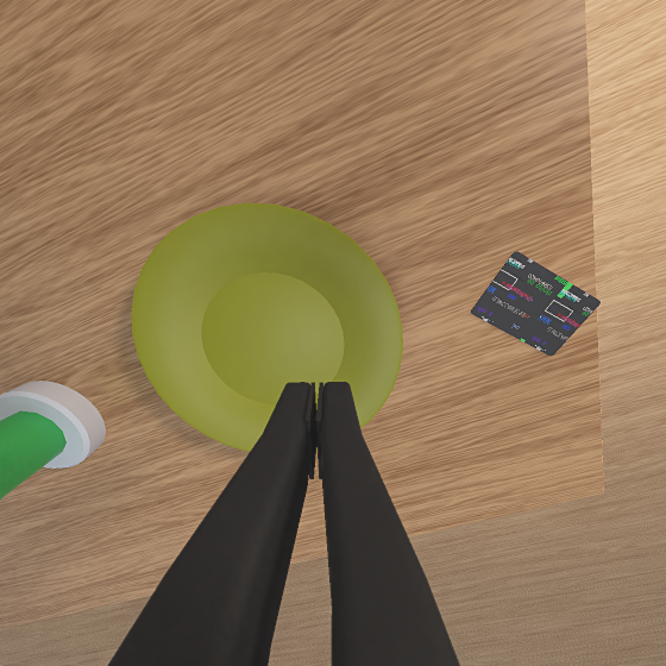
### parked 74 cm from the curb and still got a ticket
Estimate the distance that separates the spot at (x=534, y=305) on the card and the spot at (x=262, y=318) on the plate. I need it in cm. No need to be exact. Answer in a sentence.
The Euclidean distance from the spot at (x=534, y=305) on the card to the spot at (x=262, y=318) on the plate measures 22 cm.

